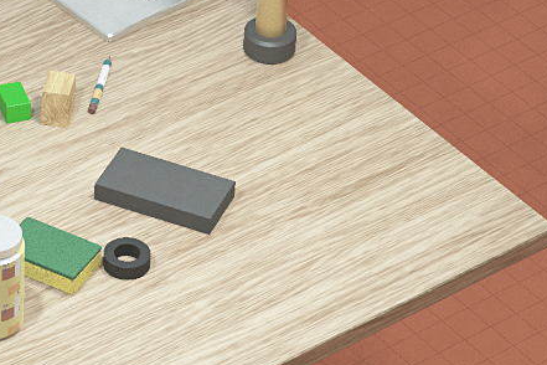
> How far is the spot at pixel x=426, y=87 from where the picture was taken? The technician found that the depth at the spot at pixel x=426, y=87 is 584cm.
584cm
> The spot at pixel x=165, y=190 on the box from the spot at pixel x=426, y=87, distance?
about 178cm
